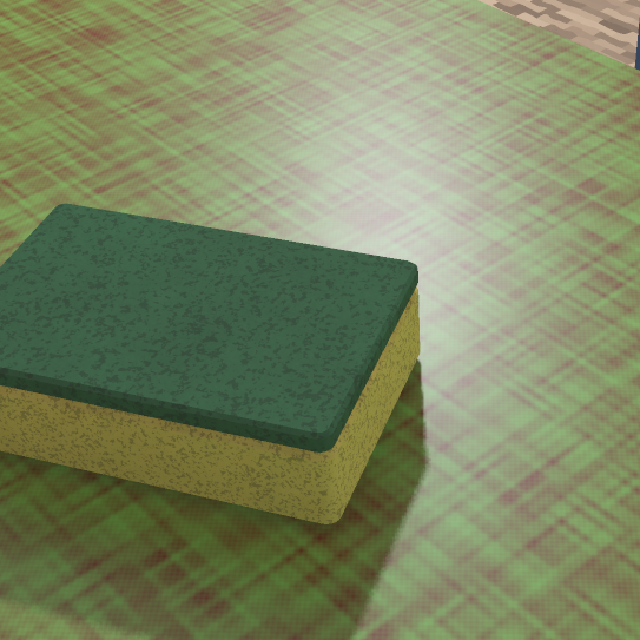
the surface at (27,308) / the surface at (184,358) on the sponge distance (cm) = 4.6
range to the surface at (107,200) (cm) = 41.6
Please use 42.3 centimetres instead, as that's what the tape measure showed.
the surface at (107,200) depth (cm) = 42.3
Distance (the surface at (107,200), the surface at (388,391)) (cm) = 14
